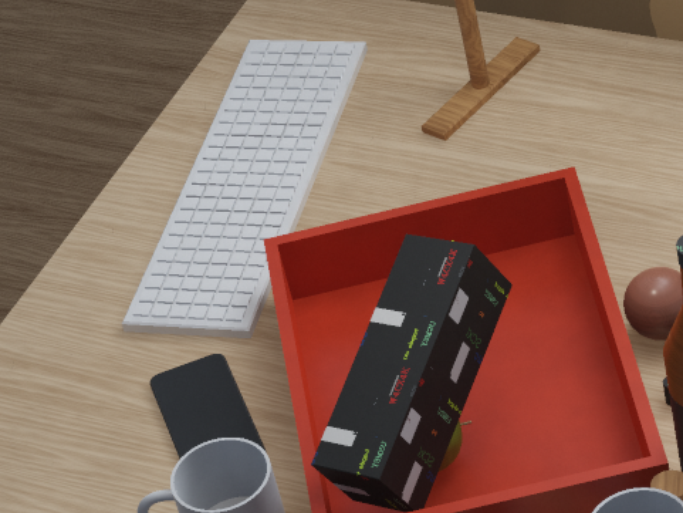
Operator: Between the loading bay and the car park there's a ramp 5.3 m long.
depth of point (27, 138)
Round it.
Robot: 4.3 m
